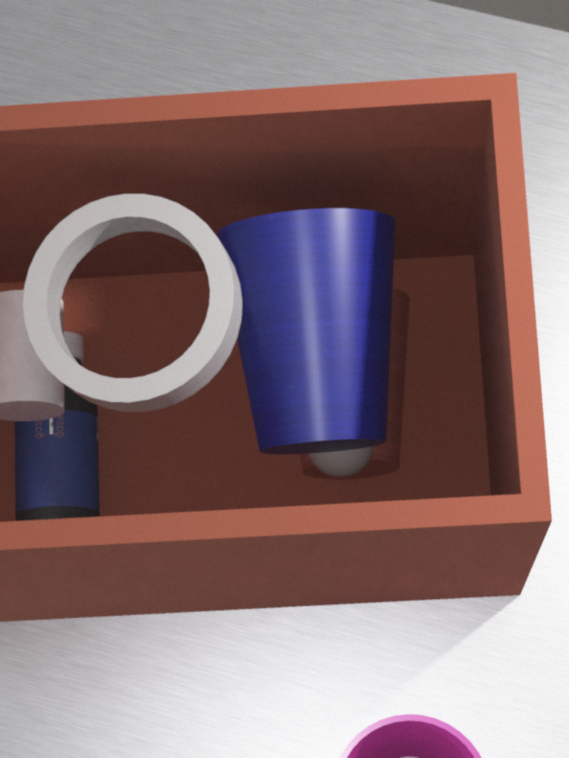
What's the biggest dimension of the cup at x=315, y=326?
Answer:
118 mm
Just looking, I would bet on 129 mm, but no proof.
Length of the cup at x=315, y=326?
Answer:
118 mm
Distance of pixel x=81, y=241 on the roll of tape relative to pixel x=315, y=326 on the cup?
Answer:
116 mm
